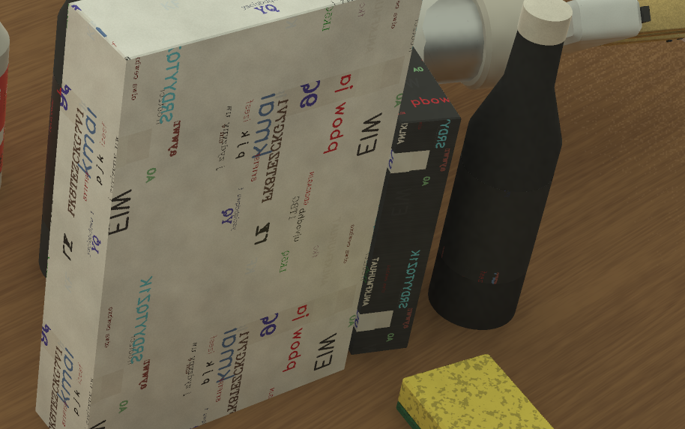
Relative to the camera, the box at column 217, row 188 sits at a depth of 104.1 centimeters.
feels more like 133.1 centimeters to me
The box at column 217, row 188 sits 104.1 centimeters from the camera.
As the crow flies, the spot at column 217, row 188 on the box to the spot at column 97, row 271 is 7.9 centimeters.
